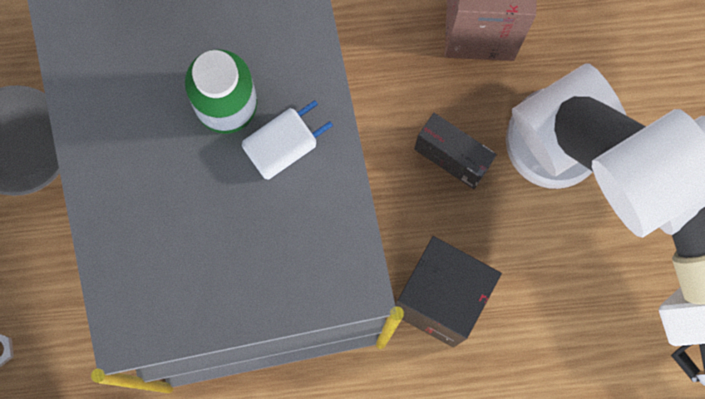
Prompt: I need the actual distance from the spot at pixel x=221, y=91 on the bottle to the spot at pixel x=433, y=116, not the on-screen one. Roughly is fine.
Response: Straight-line distance, the spot at pixel x=221, y=91 on the bottle to the spot at pixel x=433, y=116: 22 inches.

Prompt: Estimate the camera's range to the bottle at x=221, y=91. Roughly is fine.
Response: The distance between the lens and the bottle at x=221, y=91 is 45 inches.

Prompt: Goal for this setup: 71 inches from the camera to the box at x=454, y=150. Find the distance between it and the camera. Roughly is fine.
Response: The range from the camera to the box at x=454, y=150 is 65 inches.

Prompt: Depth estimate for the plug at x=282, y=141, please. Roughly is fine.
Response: In camera coordinates, the plug at x=282, y=141 has a depth of 48 inches.

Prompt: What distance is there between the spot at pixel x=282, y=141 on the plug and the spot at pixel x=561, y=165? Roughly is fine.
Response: The distance from the spot at pixel x=282, y=141 on the plug to the spot at pixel x=561, y=165 is 18 inches.

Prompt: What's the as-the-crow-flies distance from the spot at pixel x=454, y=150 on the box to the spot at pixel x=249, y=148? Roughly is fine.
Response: The direct distance between the spot at pixel x=454, y=150 on the box and the spot at pixel x=249, y=148 works out to 19 inches.

